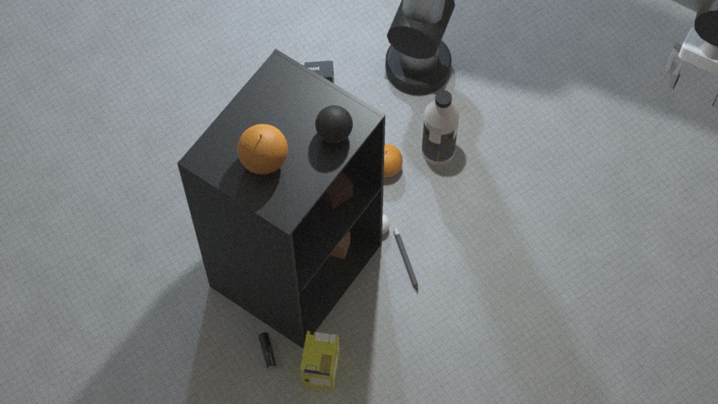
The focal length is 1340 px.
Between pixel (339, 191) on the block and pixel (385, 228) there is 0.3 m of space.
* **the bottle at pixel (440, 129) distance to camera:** 2.7 m
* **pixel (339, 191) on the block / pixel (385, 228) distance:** 0.3 m
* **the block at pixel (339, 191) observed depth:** 2.4 m
